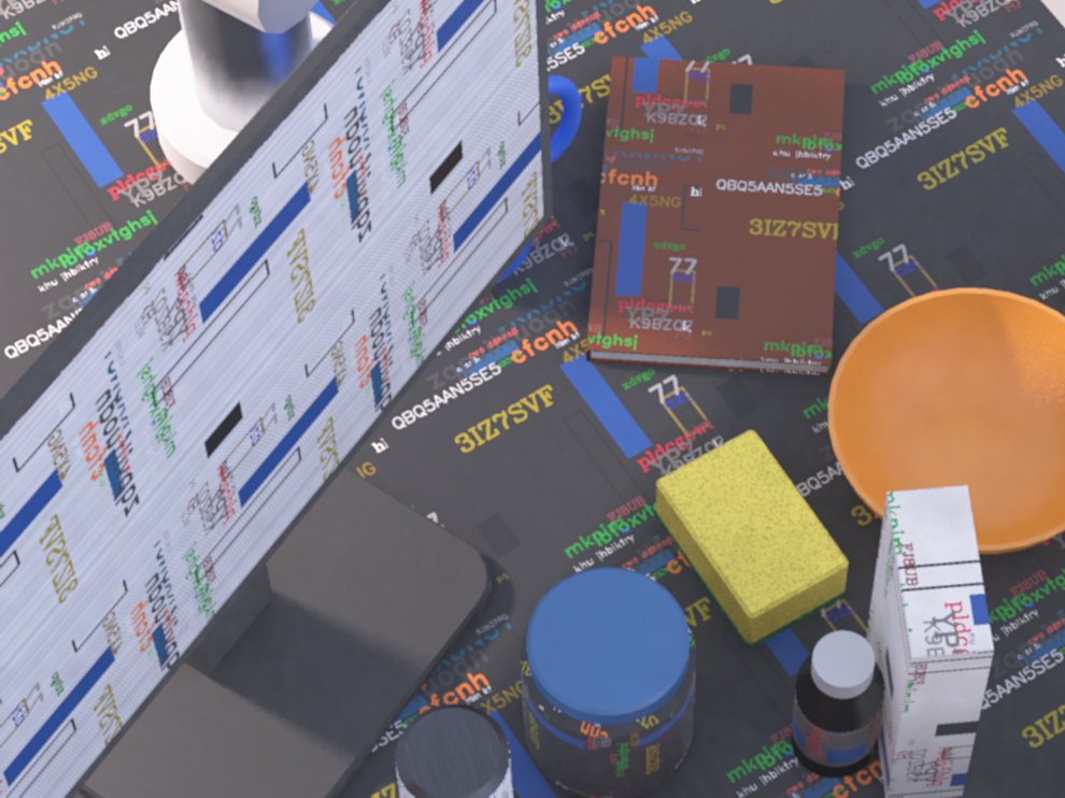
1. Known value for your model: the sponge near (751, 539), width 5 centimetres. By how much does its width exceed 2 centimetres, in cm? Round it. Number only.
3
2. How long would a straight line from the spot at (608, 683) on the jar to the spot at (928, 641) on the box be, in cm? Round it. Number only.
12
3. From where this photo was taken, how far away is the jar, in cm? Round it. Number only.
123
